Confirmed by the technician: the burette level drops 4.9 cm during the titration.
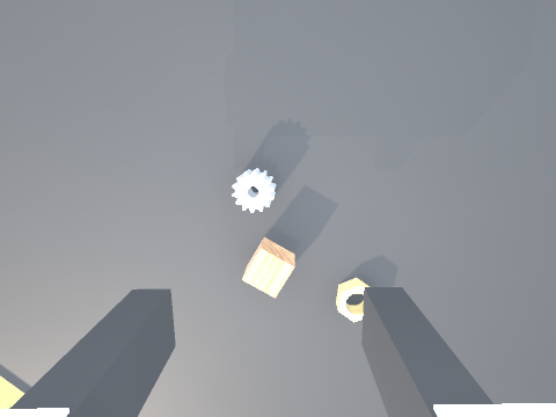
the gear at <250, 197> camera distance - 21.4 cm
